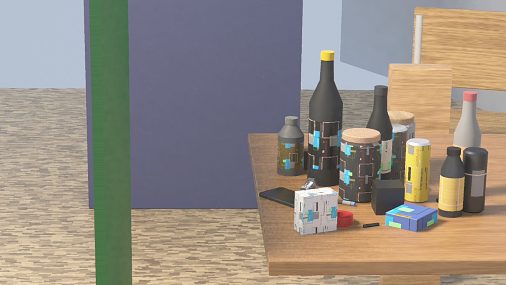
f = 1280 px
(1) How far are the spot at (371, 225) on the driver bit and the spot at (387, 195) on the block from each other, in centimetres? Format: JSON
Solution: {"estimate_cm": 10}
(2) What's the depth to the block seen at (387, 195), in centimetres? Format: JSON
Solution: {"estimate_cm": 269}
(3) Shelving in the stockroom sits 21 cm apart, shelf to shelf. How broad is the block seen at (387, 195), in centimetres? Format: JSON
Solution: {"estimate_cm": 7}
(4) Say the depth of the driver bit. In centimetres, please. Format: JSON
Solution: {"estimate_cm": 263}
